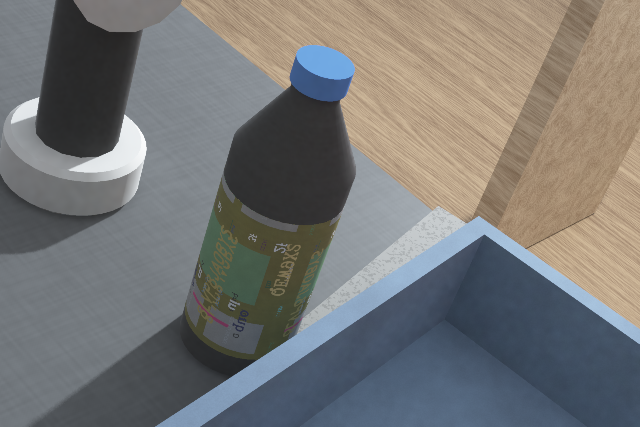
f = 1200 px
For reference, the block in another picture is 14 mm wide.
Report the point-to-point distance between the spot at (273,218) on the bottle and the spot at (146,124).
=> ~267 mm
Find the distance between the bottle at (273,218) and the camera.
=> ~610 mm
